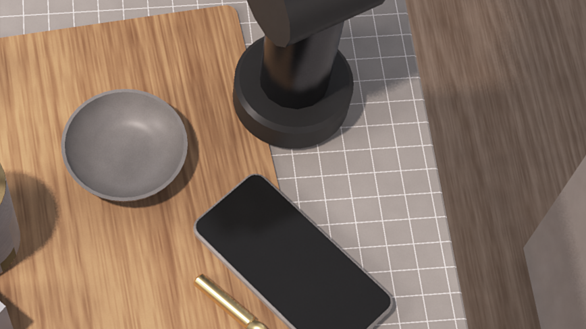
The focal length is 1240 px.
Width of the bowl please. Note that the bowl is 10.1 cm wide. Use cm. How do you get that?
Physical size = 10.1 cm, as given
Answer: 10.1 cm
